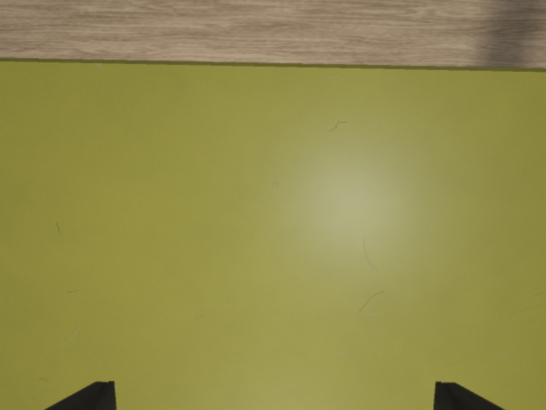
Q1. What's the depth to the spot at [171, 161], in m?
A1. 0.185 meters.

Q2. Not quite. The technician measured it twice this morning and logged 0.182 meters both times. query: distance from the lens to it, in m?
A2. 0.182 meters.

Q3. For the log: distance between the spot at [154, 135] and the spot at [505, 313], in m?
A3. 0.191 meters.

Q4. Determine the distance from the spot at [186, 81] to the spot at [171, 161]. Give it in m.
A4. 0.037 meters.

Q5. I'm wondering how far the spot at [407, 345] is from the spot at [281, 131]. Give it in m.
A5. 0.125 meters.

